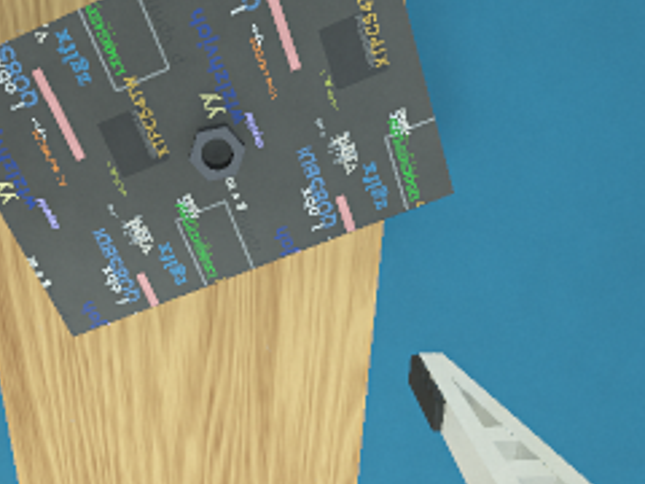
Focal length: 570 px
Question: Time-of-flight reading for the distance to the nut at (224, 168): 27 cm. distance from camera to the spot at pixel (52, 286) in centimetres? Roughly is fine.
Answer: 29

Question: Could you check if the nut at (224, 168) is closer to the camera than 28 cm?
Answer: Yes

